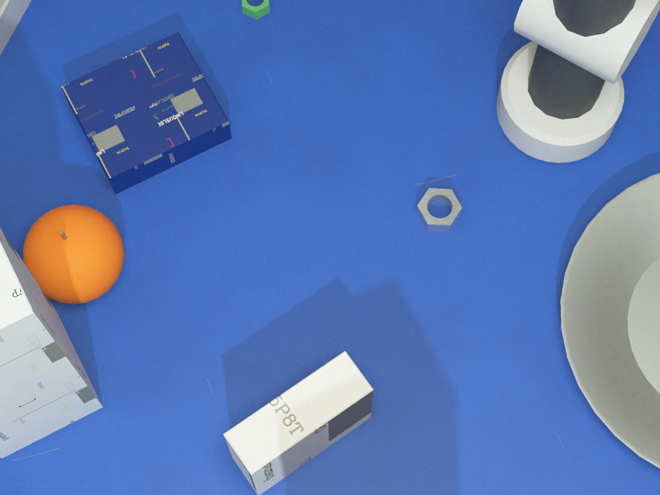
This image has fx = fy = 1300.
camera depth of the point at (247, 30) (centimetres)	92
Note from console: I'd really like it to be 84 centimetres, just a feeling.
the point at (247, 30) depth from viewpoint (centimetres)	92
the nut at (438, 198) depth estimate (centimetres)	86.6
